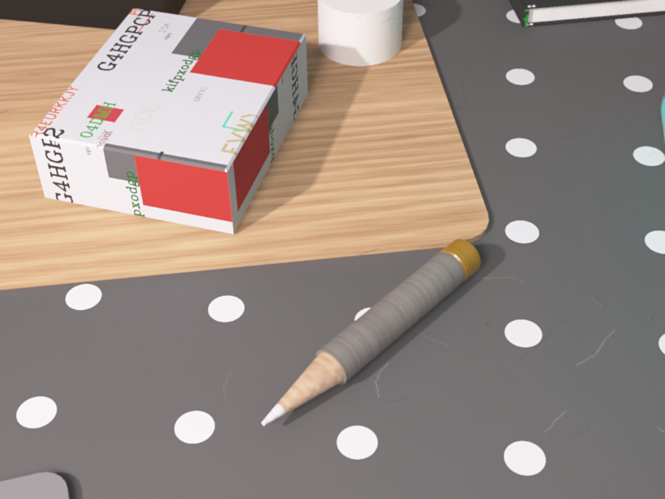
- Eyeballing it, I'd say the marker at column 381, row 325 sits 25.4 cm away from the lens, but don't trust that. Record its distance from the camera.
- 31.6 cm.
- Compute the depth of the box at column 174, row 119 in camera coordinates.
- 35.9 cm.
